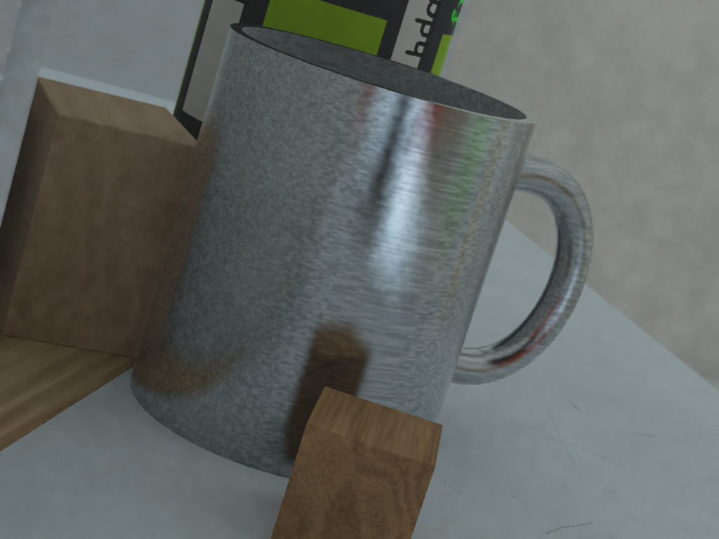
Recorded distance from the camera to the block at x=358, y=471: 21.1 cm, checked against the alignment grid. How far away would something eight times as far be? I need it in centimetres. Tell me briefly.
That would be 168.8 cm.
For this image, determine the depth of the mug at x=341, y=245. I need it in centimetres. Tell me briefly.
It's 23.2 cm away.
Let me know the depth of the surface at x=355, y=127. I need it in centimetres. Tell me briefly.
Depth: 22.8 cm.
